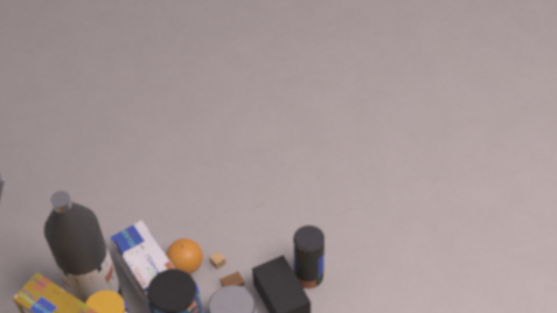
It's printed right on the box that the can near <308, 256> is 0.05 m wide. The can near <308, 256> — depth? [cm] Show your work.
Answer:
Physical size = 5.0 cm (from the question)
Edge pixels: (294, 256), (324, 256)
Size in pixels = 324 - 294 = 30 px
Focal length ≈ 970 px
Depth = focal length × physical size / size in pixels = 970 × 5.0 / 30 = 161.7 cm
